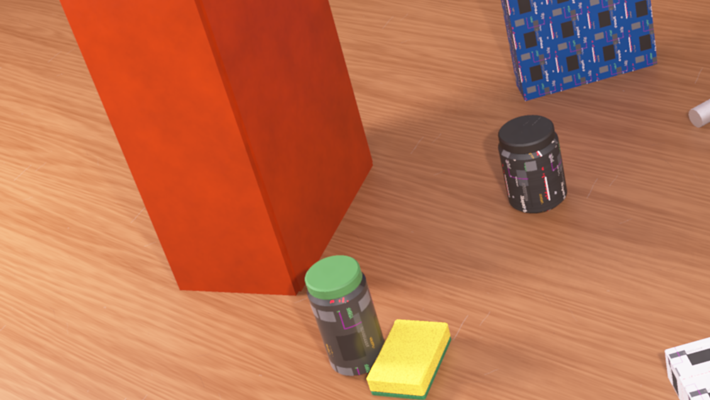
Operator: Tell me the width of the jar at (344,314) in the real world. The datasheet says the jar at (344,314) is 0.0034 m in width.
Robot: That 0.0034 m doesn't fit this picture. I'd estimate 0.06 m.
